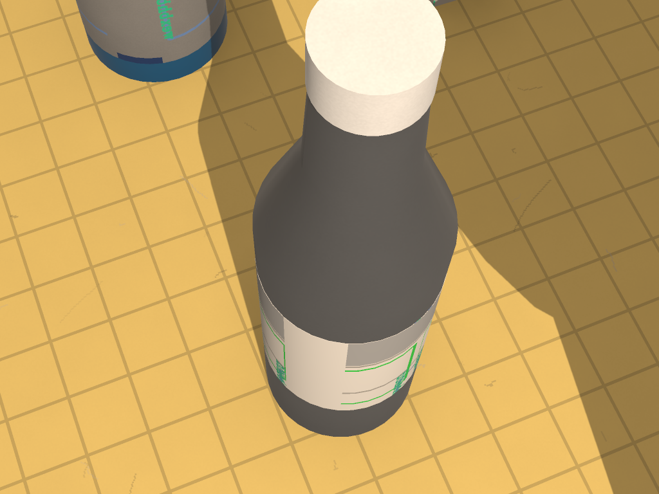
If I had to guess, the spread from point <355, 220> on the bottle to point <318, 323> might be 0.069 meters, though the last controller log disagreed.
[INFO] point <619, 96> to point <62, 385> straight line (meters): 0.278
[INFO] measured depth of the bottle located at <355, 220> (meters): 0.277
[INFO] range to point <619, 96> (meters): 0.498
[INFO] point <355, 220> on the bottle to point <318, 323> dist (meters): 0.049
